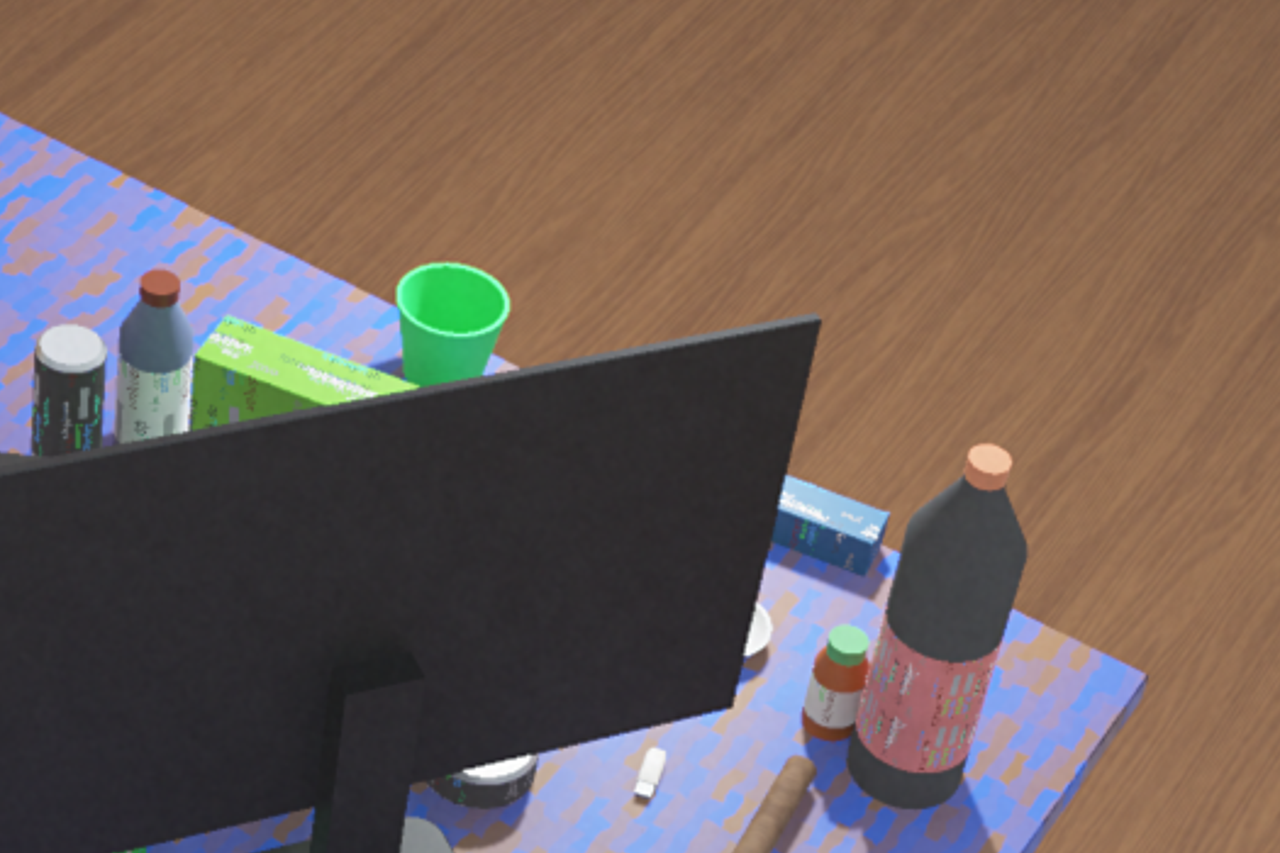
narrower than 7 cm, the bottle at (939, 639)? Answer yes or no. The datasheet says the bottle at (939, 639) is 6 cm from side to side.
Yes

